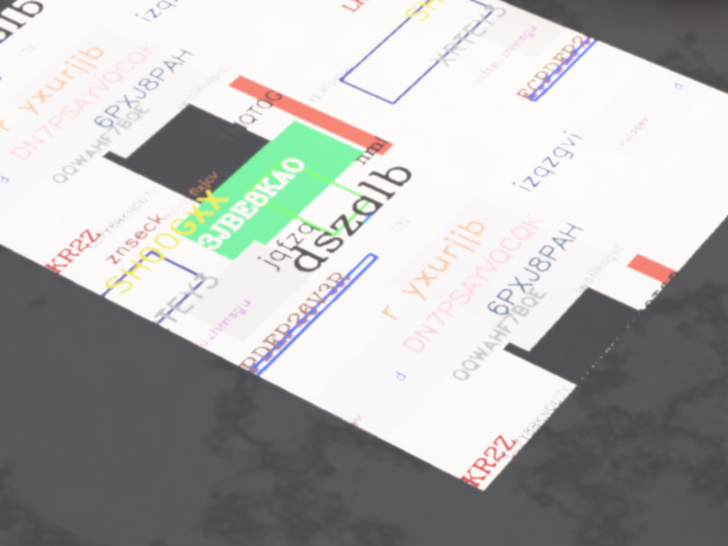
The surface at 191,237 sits 881 millimetres from the camera.
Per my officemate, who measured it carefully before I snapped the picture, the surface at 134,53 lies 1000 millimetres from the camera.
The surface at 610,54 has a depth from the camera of 983 millimetres.
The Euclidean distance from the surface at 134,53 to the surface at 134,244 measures 111 millimetres.
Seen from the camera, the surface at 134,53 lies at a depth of 1000 millimetres.
